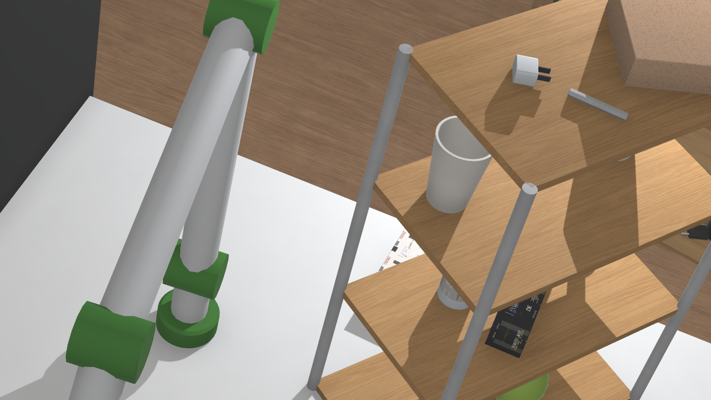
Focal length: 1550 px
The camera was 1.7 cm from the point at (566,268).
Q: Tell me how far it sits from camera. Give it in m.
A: Roughly 1.71 metres. The 1.7 cm figure must have the wrong number or unit.
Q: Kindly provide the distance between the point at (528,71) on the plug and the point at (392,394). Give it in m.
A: 0.61 metres
